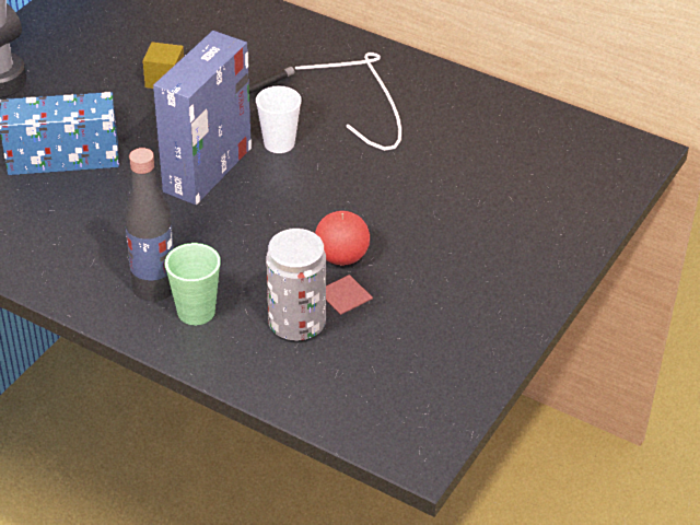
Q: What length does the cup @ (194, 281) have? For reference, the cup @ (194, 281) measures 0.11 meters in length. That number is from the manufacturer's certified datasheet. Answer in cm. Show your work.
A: Real span = 11.0 cm (your figure)
There's nothing to calculate: the length is 11.0 cm.
